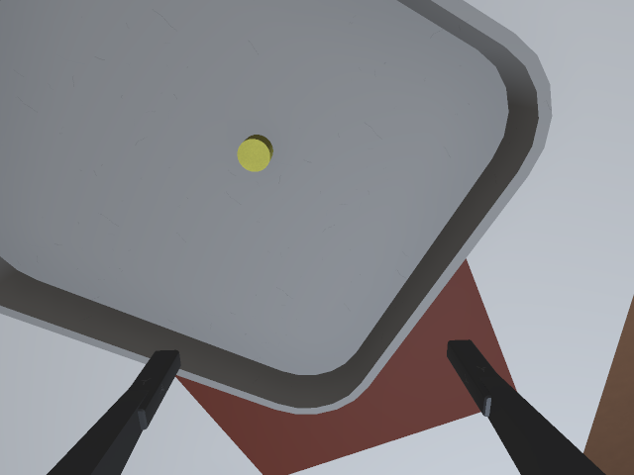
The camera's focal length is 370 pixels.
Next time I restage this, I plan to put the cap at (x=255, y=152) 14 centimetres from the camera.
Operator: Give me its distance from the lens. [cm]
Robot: 20.1 centimetres
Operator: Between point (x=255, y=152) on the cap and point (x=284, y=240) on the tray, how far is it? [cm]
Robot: 6.4 centimetres
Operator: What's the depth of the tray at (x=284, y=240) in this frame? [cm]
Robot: 23.9 centimetres
